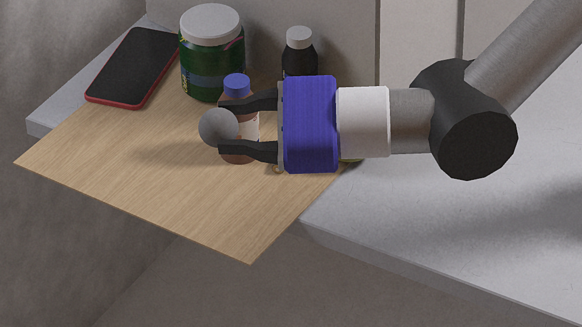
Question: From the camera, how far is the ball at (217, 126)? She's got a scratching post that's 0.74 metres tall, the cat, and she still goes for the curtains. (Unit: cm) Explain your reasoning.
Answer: Real span: about 3.9 cm
Edge pixels: (199, 135), (235, 117)
Span in pixels = sqrt((235 - 199)^2 + (135 - 117)^2) = 40 px
Focal length: about 1780 px
Depth = focal length * real span / span in pixels = 1780 * 3.9 / 40 = 173.6 cm
